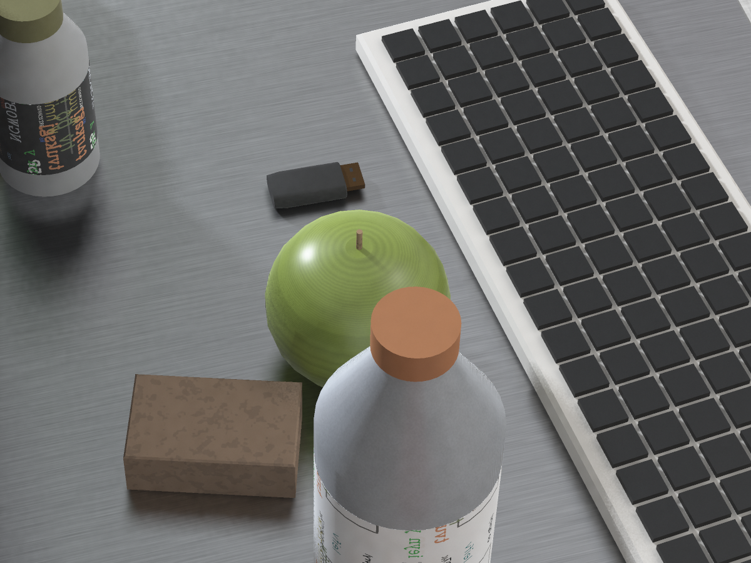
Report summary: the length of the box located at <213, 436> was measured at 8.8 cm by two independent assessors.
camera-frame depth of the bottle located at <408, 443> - 90.4 cm
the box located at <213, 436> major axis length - 8.8 cm
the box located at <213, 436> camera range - 109.2 cm
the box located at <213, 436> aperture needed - 5.9 cm
